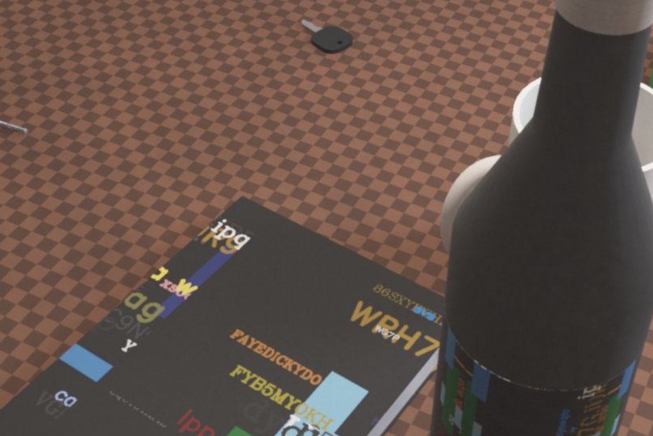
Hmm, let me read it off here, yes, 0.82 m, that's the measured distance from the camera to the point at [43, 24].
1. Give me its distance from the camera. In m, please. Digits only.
0.82
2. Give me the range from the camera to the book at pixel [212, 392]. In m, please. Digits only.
0.556
